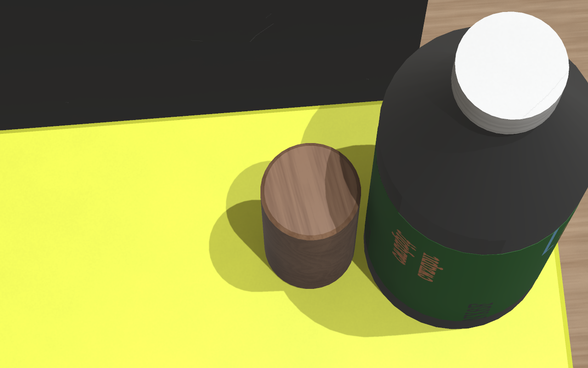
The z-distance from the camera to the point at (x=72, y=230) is 67.7 cm.
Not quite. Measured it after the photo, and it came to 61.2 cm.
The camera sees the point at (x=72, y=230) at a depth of 61.2 cm.
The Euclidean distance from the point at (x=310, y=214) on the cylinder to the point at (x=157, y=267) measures 8.5 cm.
